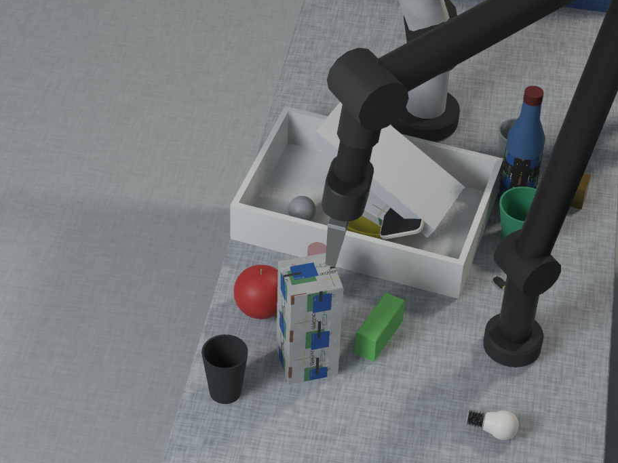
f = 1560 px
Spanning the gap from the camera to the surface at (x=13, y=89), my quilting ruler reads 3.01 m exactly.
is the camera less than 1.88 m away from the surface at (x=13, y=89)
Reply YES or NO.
NO.
